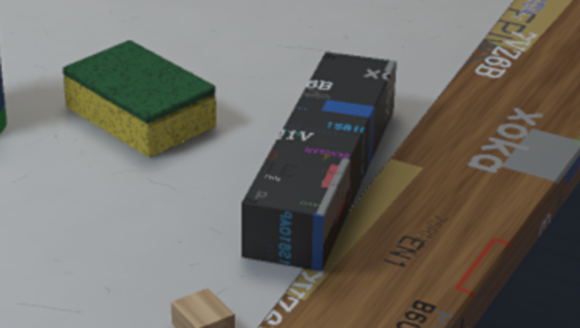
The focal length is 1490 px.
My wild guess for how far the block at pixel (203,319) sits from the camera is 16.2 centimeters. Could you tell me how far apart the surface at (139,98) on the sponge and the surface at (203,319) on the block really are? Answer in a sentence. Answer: It's about 21.3 centimeters.
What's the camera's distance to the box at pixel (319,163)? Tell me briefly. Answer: Around 87.7 centimeters.
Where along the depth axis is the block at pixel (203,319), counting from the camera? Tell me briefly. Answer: 79 centimeters, roughly.
